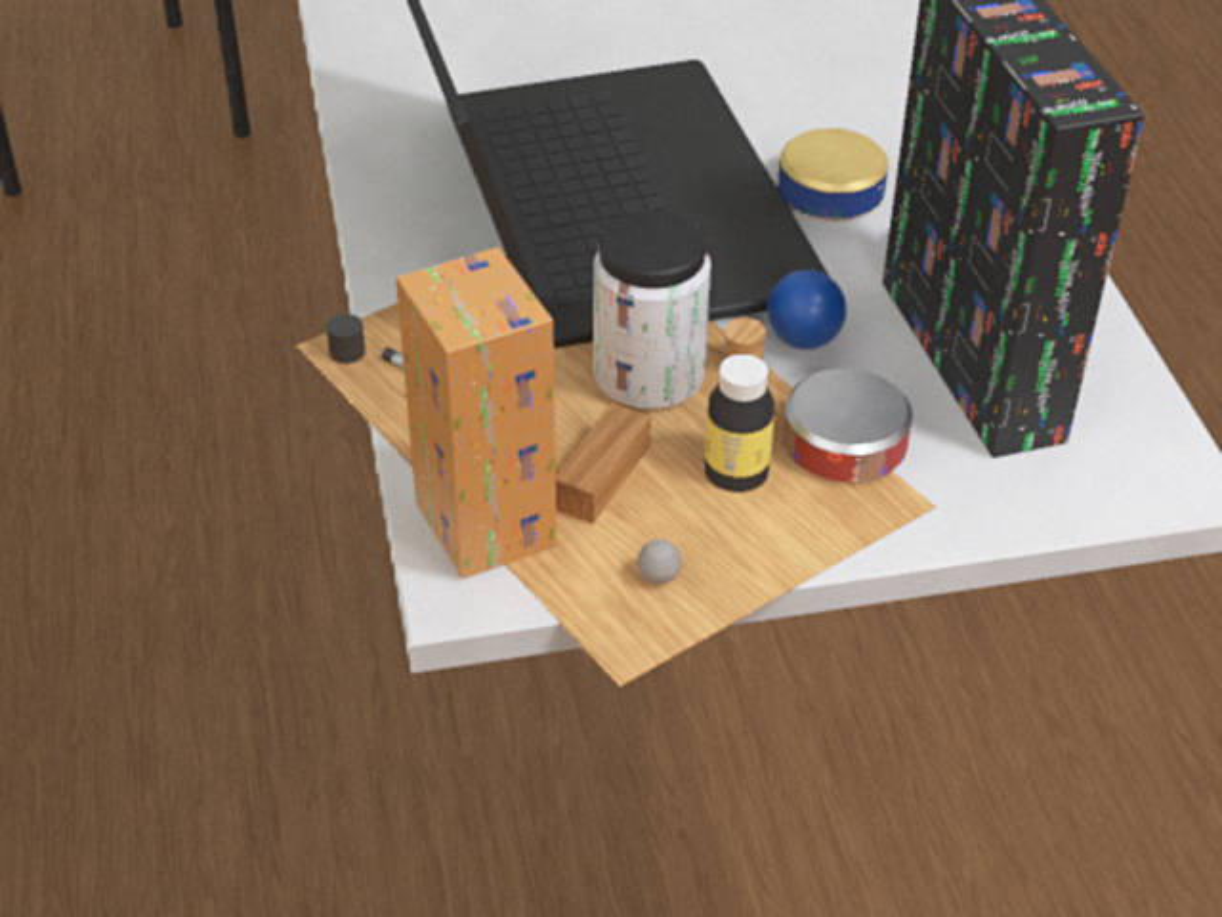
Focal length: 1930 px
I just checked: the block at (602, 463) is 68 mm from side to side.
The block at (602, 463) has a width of 68 mm.
